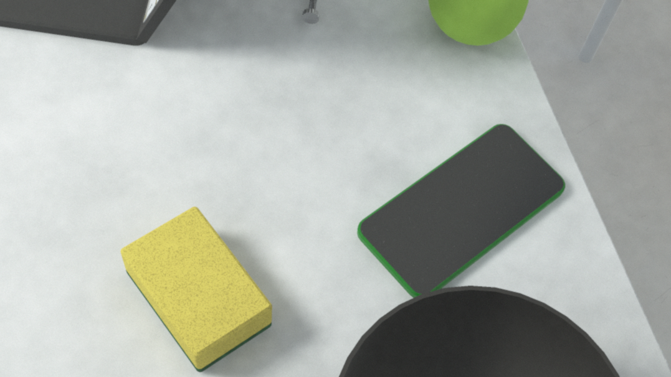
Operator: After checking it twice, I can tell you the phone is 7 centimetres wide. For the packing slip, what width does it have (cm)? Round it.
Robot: 7 centimetres
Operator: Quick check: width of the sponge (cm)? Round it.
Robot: 6 centimetres
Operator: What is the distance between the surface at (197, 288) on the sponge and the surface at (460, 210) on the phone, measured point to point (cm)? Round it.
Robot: 19 centimetres
